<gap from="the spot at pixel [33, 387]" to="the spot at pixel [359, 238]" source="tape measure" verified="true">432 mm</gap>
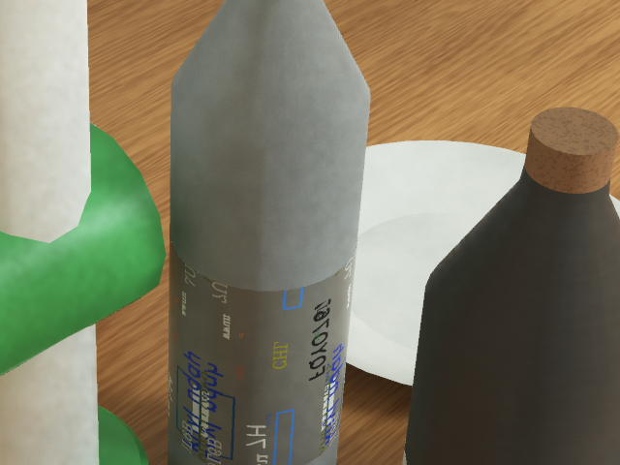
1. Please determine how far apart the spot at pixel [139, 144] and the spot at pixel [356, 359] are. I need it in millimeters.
348 mm.
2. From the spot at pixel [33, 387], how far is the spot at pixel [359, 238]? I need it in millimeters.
432 mm.
